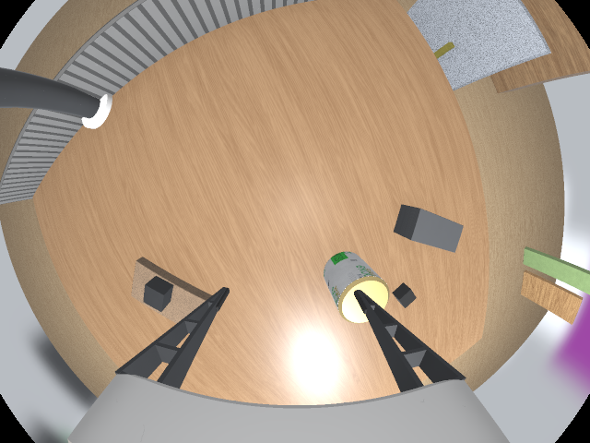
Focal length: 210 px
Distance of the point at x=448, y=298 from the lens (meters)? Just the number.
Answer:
0.399
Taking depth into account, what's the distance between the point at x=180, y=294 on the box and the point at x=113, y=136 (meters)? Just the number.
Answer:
0.336
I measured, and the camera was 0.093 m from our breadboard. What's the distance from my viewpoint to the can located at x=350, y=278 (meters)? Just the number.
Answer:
0.26
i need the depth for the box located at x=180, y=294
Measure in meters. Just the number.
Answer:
0.325
